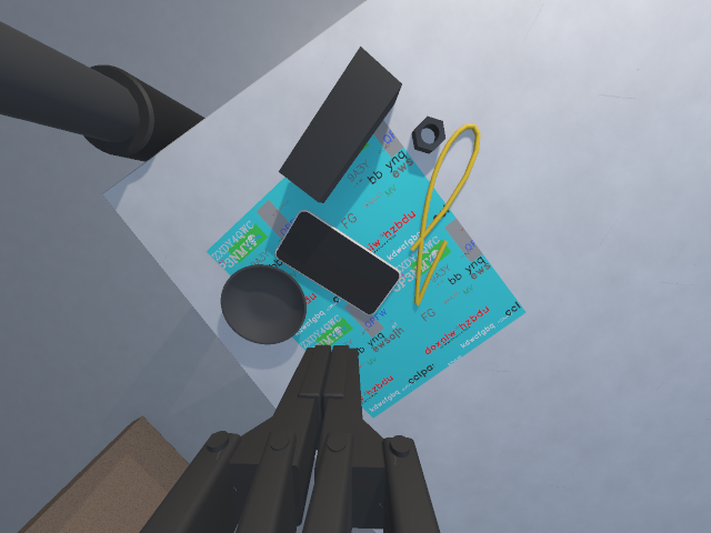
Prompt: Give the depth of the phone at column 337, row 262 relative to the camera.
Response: It's 0.324 m away.

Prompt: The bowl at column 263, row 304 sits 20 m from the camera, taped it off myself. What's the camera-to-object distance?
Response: Roughly 0.342 m. The 20 m figure must have the wrong number or unit.

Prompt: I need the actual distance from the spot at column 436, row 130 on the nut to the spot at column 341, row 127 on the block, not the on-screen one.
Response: About 0.114 m.

